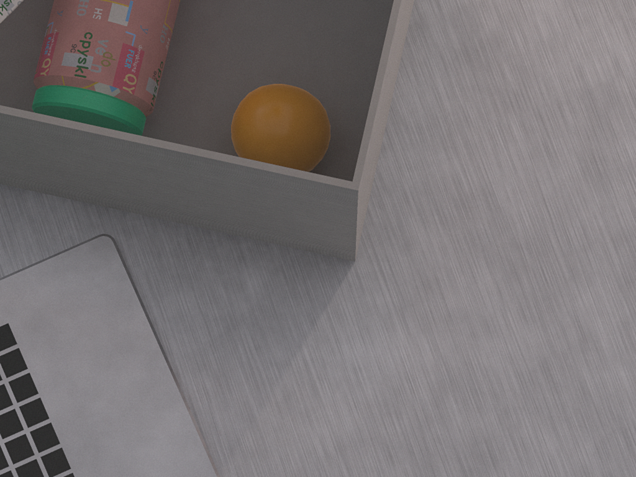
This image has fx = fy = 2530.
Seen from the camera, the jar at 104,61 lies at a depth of 1.7 m.
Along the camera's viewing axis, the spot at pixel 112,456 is 1.7 m out.
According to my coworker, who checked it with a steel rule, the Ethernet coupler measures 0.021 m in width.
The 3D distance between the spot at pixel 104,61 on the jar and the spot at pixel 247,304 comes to 0.2 m.
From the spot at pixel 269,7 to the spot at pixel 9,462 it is 0.4 m.
